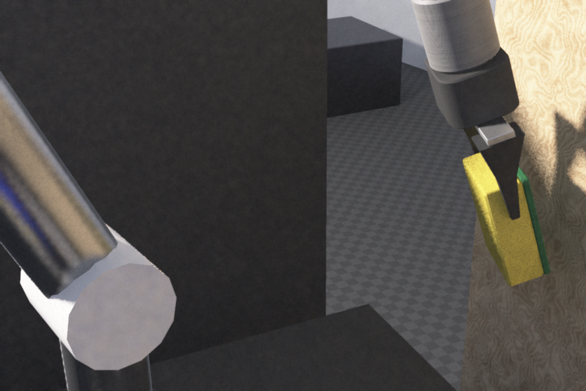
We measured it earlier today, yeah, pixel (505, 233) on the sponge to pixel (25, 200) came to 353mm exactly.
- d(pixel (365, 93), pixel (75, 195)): 2571mm
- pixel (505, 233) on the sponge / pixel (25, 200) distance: 353mm
